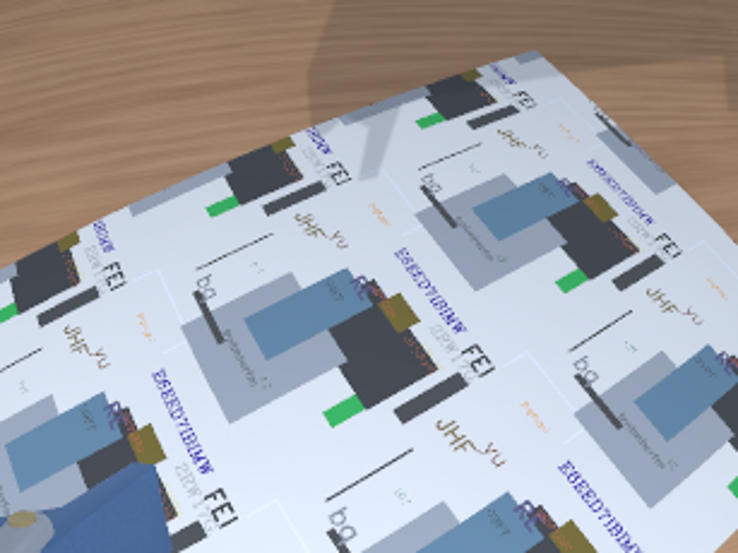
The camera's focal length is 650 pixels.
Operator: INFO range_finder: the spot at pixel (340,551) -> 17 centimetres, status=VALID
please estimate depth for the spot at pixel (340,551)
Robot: That's 17 centimetres.
